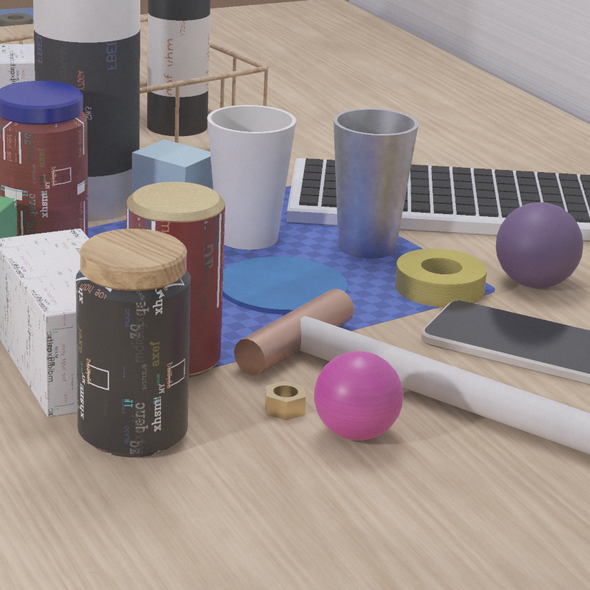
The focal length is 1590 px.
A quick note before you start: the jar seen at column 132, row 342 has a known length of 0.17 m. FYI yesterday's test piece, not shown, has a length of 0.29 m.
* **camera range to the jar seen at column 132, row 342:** 1.151 m.
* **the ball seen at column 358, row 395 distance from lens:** 1.192 m.
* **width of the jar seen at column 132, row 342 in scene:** 0.082 m.
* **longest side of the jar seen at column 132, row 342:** 0.17 m.
